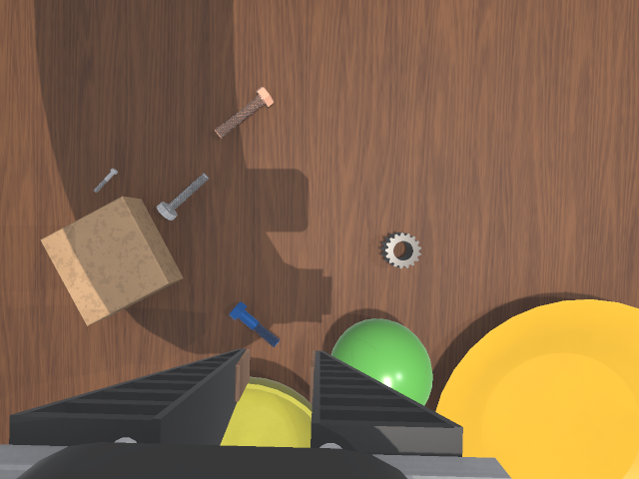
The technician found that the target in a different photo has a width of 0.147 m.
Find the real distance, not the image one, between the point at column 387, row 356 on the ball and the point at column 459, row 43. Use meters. 0.227 m
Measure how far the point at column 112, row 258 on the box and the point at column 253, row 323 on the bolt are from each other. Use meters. 0.107 m
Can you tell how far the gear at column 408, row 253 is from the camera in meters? 0.238 m
